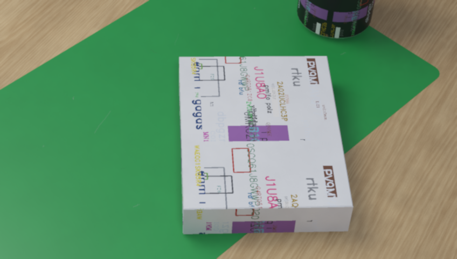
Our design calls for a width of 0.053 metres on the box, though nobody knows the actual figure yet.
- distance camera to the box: 0.822 metres
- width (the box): 0.134 metres
